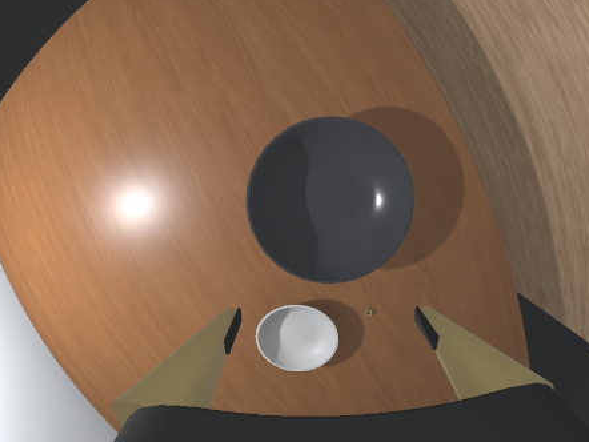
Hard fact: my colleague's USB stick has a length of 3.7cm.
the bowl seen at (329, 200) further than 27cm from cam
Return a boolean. True
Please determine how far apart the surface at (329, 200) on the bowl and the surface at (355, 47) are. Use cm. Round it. 20cm
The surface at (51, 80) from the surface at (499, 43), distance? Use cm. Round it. 76cm
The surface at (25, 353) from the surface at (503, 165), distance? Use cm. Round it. 111cm
